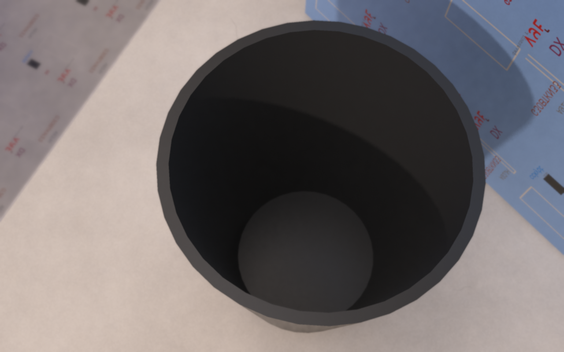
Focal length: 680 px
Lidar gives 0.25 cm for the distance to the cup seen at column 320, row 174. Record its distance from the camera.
I think there's been a mix-up: it looks like 0.25 metres, not 0.25 cm.
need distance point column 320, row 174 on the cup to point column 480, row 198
0.093 metres
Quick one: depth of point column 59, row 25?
1.369 metres
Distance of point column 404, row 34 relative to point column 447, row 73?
0.021 metres
